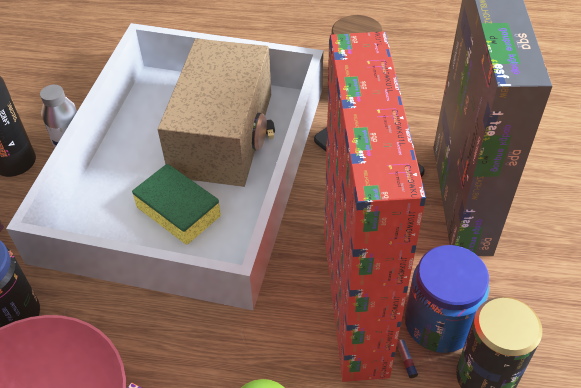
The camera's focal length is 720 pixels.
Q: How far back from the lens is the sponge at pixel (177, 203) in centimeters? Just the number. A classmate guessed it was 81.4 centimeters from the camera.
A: 92.5
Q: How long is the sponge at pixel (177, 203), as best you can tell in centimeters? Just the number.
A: 10.4
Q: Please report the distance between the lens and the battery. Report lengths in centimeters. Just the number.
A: 81.2
